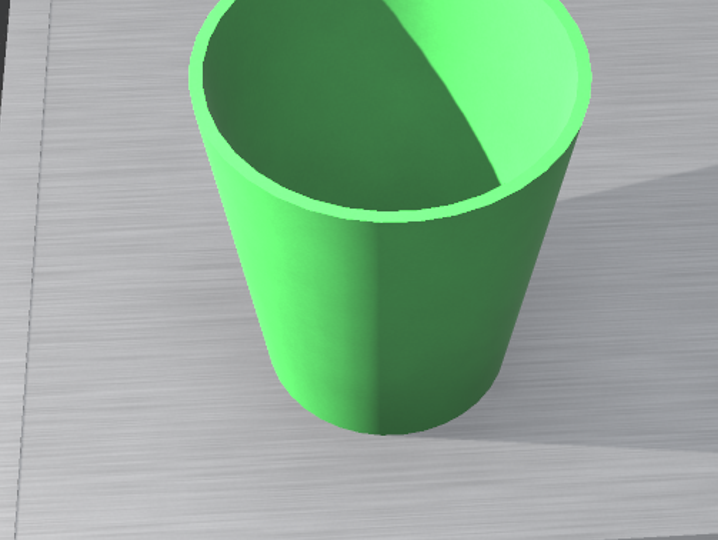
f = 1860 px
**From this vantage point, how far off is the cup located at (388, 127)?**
Approximately 480 millimeters.

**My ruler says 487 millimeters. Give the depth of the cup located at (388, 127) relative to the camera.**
487 millimeters.

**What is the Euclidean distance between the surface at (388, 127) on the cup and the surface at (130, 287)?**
Approximately 85 millimeters.

